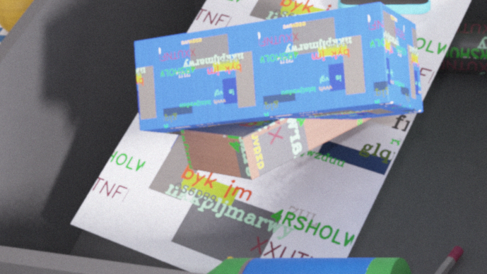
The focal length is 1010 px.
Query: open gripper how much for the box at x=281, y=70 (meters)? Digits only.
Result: 0.064
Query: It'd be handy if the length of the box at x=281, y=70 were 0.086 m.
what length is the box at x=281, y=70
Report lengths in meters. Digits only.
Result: 0.189
